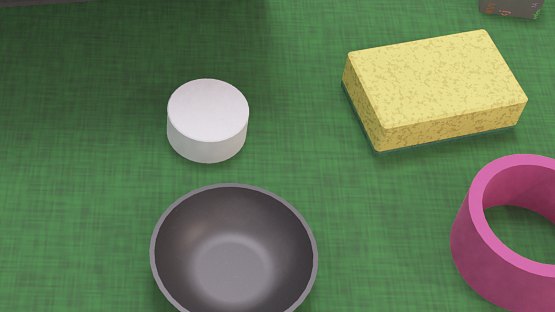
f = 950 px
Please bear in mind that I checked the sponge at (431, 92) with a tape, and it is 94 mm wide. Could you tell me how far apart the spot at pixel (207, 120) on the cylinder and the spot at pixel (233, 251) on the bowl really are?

It comes to 113 mm.

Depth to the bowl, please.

The camera is 735 mm from the bowl.

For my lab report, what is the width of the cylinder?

66 mm wide.

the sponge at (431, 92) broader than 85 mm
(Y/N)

Y

